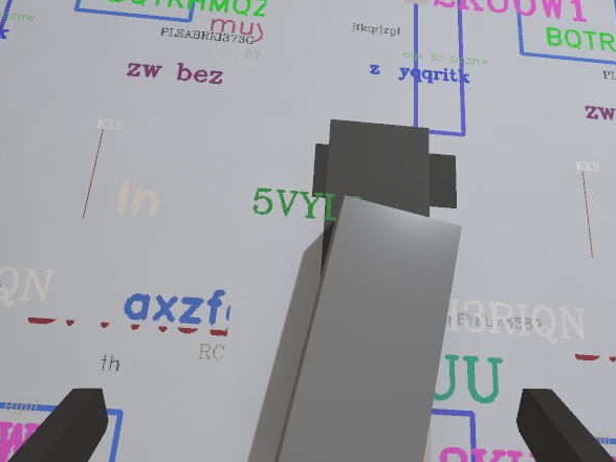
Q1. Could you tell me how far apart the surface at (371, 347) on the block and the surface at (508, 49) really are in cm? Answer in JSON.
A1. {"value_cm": 21.8}

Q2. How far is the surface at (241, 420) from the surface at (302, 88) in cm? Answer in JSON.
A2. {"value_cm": 19}

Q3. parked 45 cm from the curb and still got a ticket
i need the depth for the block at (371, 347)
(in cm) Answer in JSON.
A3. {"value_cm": 17}

